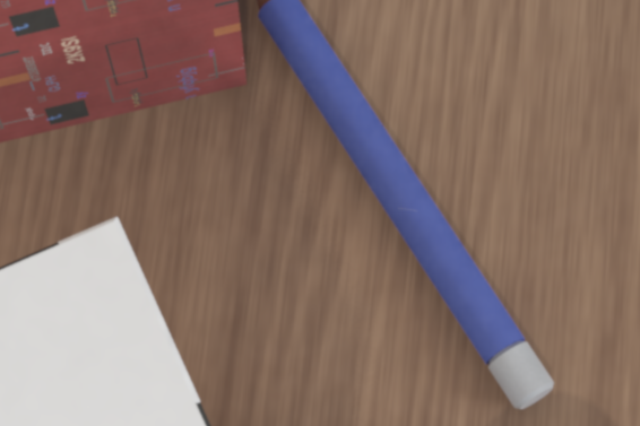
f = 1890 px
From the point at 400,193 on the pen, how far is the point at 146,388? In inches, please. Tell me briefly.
Looks like 6.6 inches.
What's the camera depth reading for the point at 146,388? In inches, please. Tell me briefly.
11.3 inches from the camera.
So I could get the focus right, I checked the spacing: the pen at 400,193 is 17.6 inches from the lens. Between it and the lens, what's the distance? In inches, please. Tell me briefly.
From what you told me, 17.6 inches.
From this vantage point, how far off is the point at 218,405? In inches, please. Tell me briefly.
The depth is 17.4 inches.
